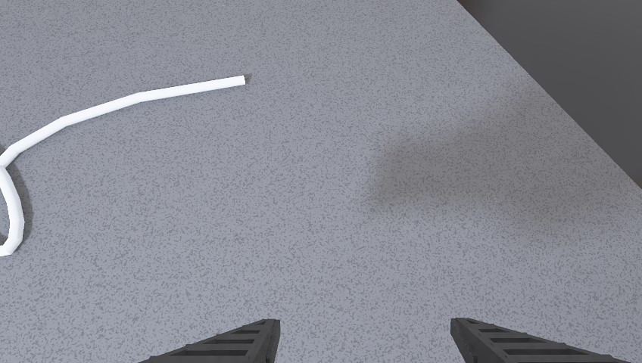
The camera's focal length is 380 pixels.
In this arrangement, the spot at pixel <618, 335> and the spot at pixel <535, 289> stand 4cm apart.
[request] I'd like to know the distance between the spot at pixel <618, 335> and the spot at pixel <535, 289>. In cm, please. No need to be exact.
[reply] 4cm
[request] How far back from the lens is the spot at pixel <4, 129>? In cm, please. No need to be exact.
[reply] 22cm
